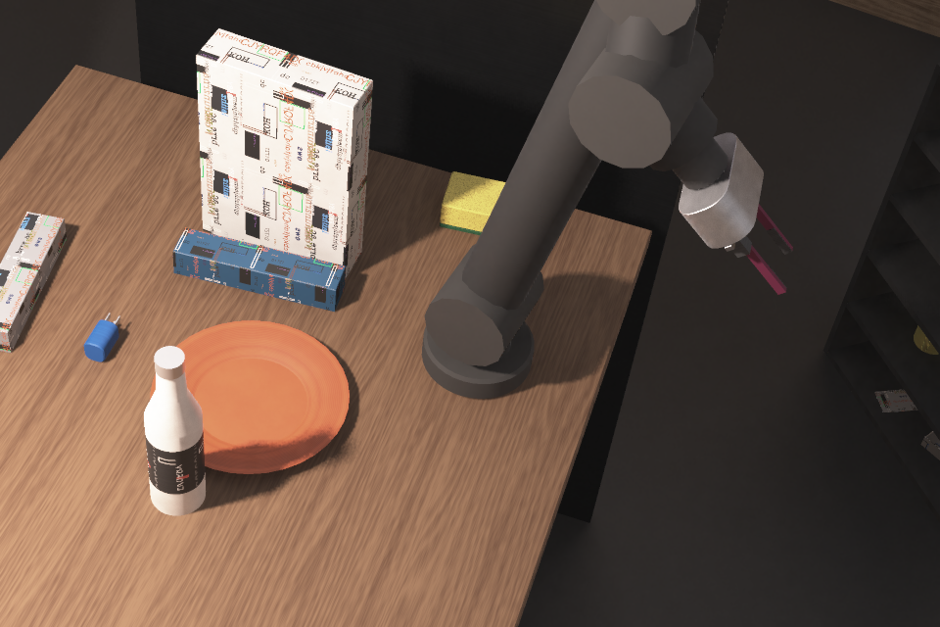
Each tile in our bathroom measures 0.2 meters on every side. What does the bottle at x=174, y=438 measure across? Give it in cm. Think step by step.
Depth ≈ 165.5 cm
Opposite edges: (144, 432), (203, 429)
Span in pixels = √((203 − 144)² + (432 − 429)²) = 59 px
Focal length ≈ 1600 px
True span = depth × span in pixels / focal length = 165.5 × 59 / 1600 = 6.1 cm
